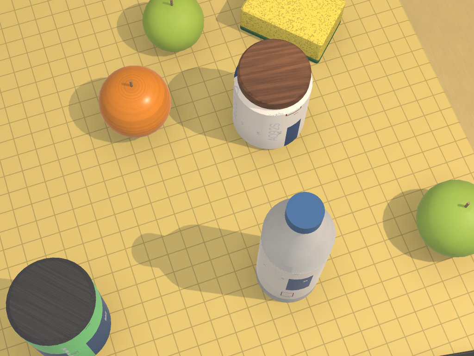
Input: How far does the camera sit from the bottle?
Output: Roughly 0.65 m from the viewpoint.
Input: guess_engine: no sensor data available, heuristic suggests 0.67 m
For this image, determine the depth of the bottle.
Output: About 0.65 m.
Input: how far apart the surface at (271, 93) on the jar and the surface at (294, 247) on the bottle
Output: About 0.167 m.
